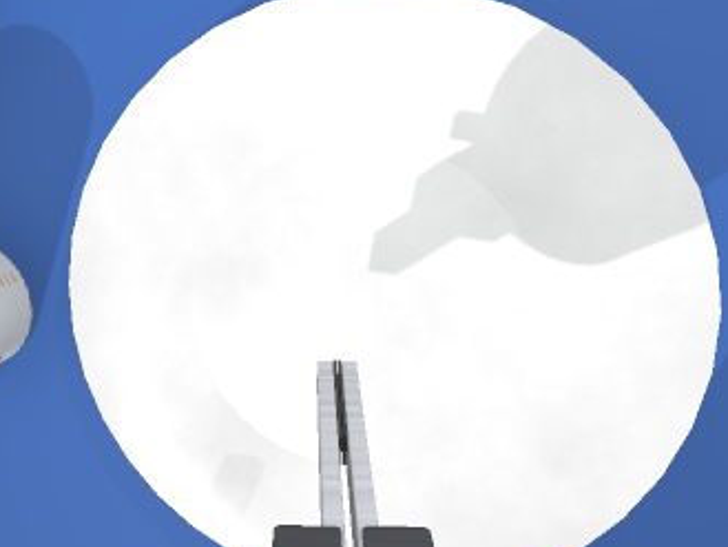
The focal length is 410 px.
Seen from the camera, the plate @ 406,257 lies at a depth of 6.9 inches.
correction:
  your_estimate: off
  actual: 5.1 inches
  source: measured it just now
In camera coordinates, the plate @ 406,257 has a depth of 5.1 inches.
